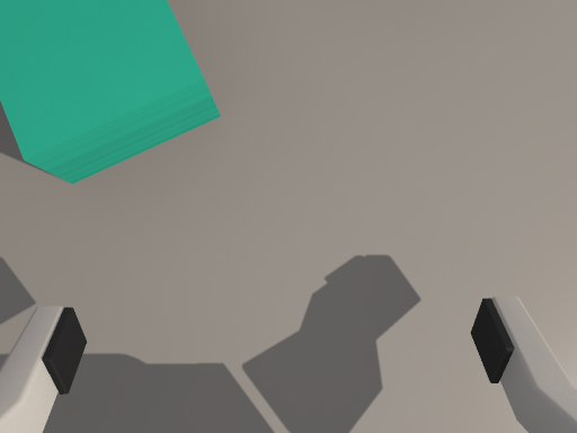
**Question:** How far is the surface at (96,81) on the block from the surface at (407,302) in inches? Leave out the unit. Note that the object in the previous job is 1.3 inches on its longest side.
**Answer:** 4.6

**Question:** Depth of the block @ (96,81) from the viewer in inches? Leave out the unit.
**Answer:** 5.5

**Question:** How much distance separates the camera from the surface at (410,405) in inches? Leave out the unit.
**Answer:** 6

